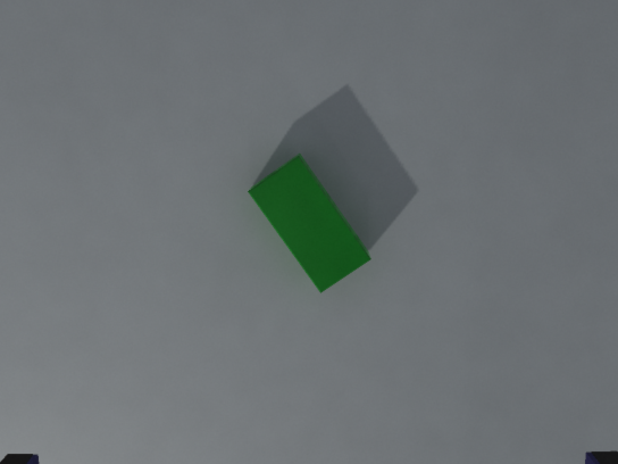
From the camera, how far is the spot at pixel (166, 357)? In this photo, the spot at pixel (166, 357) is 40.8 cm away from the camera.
40.8 cm
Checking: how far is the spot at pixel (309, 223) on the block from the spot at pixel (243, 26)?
11.8 cm
